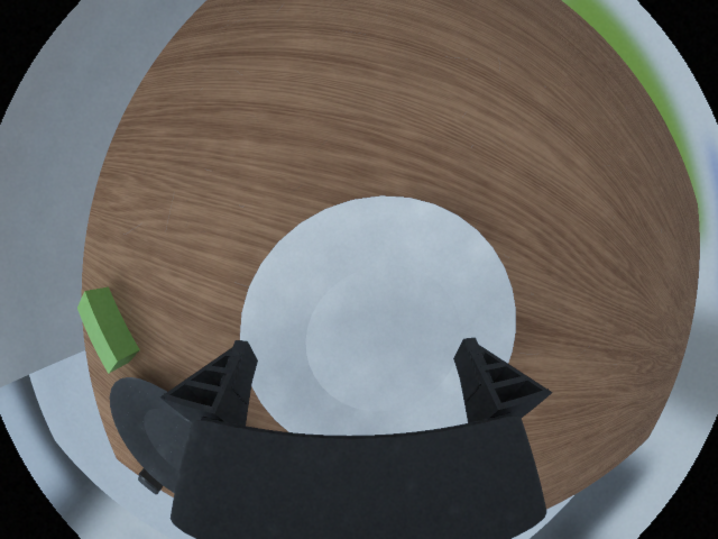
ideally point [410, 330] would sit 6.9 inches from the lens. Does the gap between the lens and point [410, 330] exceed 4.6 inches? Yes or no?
yes
